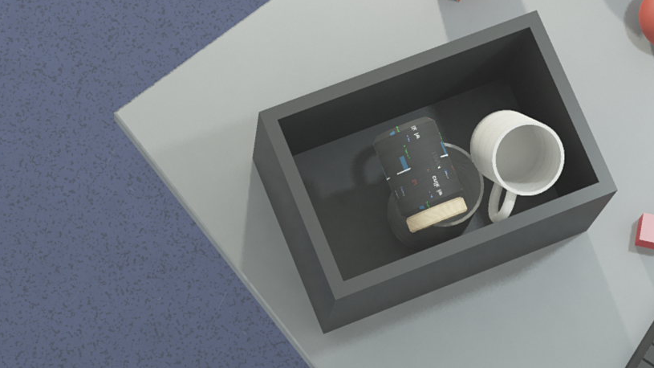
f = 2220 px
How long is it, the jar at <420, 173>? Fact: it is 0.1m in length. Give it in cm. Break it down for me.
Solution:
True span = 10.0 cm (from the question)
Answer: 10.0 cm
